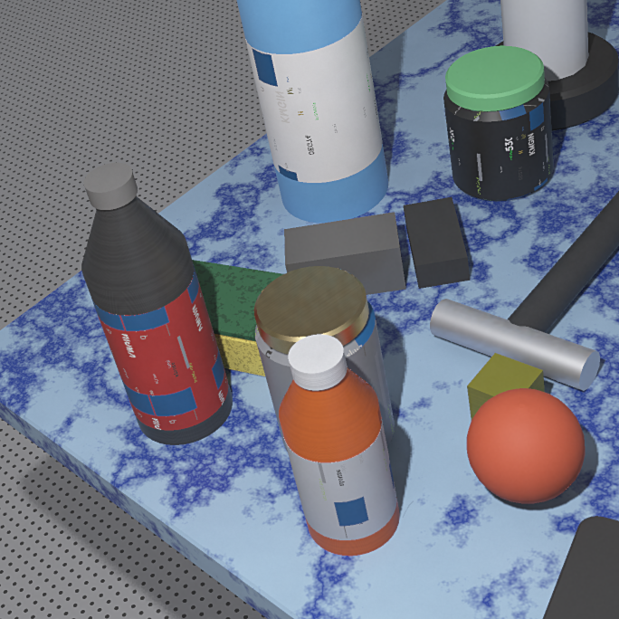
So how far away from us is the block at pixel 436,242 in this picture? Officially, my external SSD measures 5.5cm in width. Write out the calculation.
Physical span ~ 3.7 cm
Edge pixels: (411, 247), (461, 237)
Apparent span = sqrt((461 - 411)**2 + (247 - 237)**2) = 51 px
Focal length ~ 1220 px
Distance = focal length * physical span / apparent span = 1220 * 3.7 / 51 = 88.5 cm
